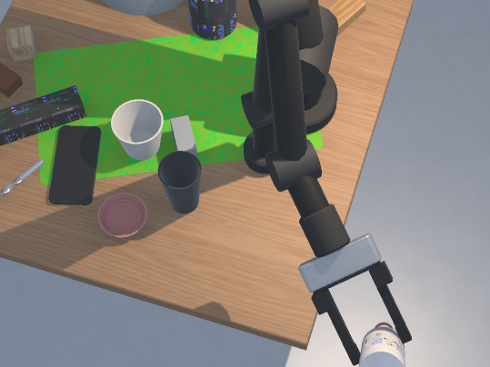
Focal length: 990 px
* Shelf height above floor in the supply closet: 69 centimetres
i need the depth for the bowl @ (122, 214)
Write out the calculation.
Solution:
True size ≈ 7.7 cm
Edges: (105, 232), (139, 198)
Apparent size = √((139 − 105)² + (232 − 198)²) = 48 px
Depth = focal length × true size / apparent size = 990 × 7.7 / 48 = 158.8 cm
